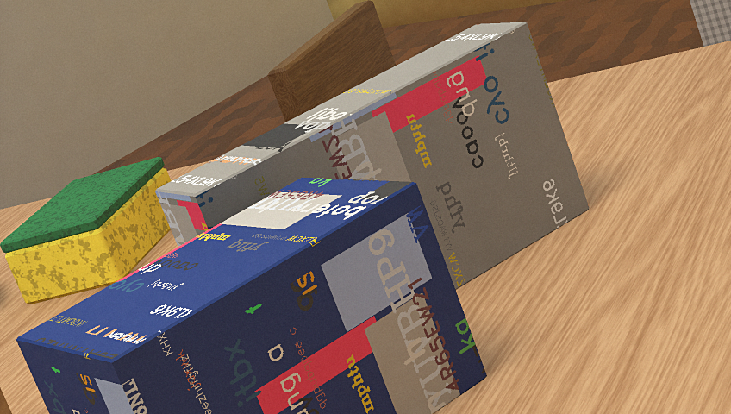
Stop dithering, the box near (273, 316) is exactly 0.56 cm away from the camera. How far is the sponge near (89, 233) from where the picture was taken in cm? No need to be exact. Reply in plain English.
The sponge near (89, 233) sits about 89 cm away.
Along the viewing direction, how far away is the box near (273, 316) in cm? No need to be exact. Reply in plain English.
That 0.56 cm doesn't fit this picture. I'd estimate 56 cm.
